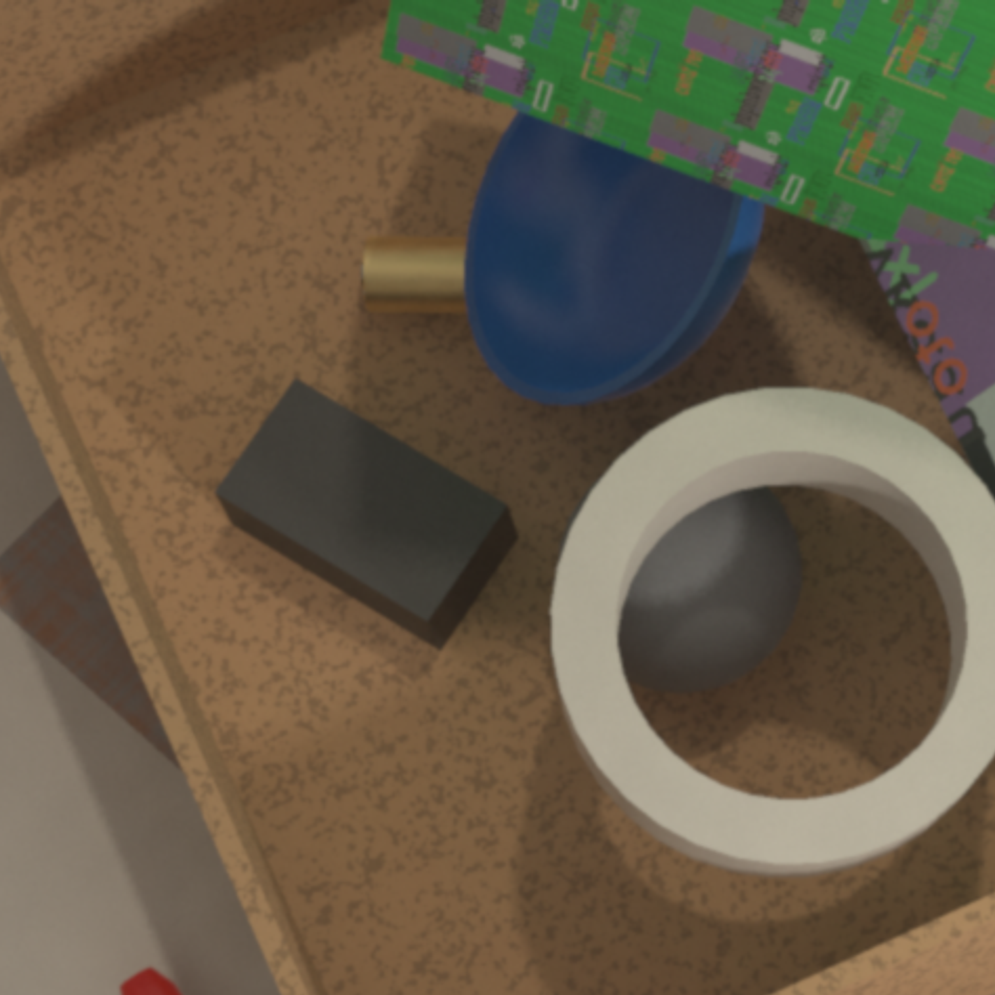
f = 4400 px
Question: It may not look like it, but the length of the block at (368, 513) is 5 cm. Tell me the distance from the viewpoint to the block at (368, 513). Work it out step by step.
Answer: Real size: about 5.0 cm (as stated)
Endpoints: (249, 442), (485, 584)
Apparent size = sqrt((485 - 249)^2 + (584 - 442)^2) = 275 px
Distance from the camera = focal length * real size / apparent size = 4400 * 5.0 / 275 = 80.0 cm
